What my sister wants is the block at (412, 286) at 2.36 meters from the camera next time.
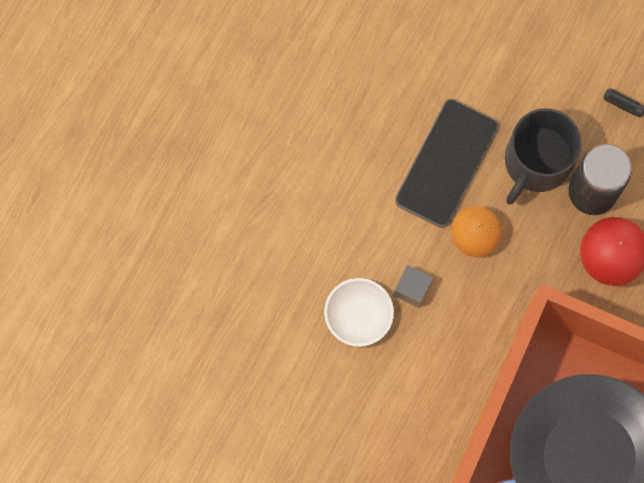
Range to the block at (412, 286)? 2.65 meters.
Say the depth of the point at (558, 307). 2.58 meters.
